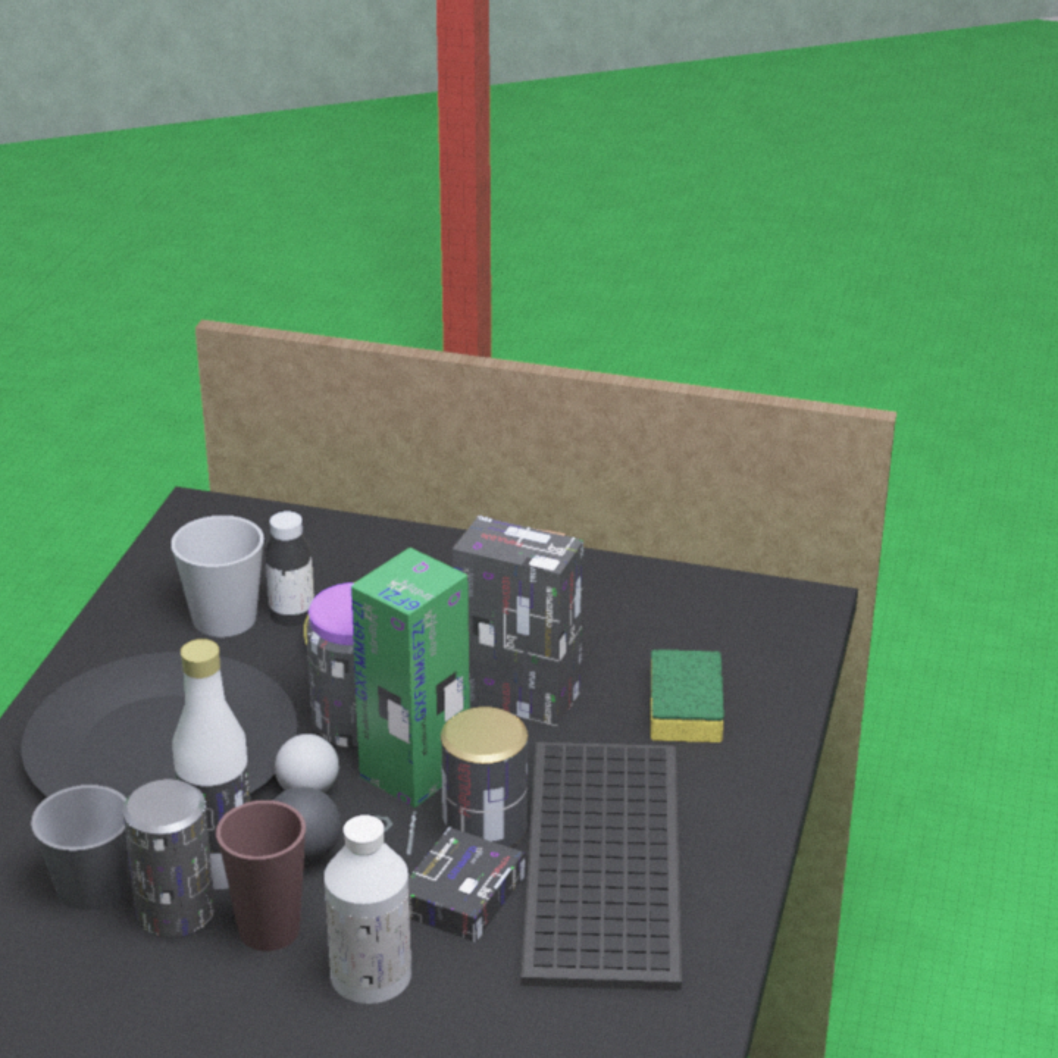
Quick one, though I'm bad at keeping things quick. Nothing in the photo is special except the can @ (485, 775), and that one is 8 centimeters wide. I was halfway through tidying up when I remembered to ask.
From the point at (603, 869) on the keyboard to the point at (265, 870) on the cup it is 34 centimeters.
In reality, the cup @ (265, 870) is 7 centimeters wide.
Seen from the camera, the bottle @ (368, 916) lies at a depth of 189 centimeters.
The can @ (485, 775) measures 8 centimeters across.
